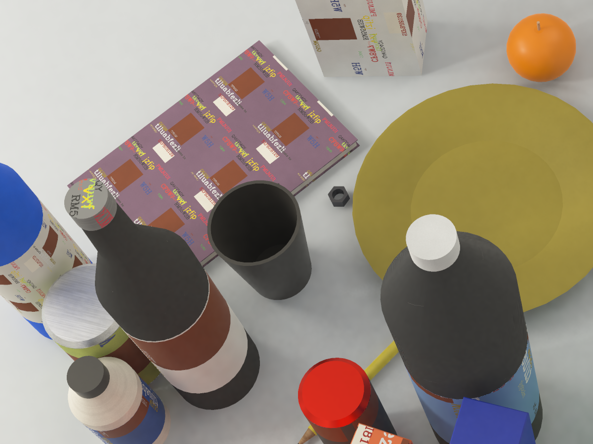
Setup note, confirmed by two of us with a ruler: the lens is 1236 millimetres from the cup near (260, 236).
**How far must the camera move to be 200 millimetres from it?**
It works out to 1036 millimetres.

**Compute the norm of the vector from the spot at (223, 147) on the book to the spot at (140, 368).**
It comes to 253 millimetres.

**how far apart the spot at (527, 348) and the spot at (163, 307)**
Straight line: 281 millimetres.

